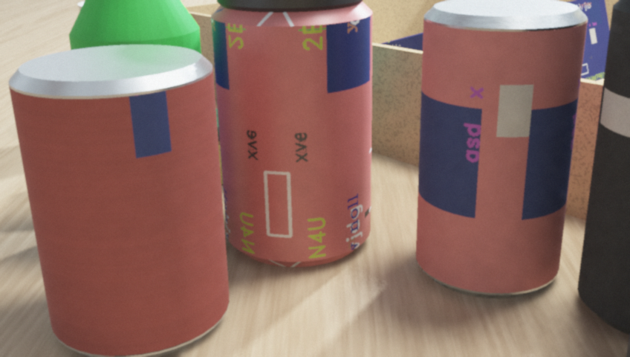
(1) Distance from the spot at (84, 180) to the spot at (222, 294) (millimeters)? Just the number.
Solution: 79
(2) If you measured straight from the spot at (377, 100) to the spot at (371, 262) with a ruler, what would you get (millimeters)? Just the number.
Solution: 167
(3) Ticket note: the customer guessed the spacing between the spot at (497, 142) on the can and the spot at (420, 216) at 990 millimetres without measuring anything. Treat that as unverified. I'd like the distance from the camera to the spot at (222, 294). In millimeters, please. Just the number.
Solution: 294
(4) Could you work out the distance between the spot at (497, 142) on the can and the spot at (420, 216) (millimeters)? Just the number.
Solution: 57
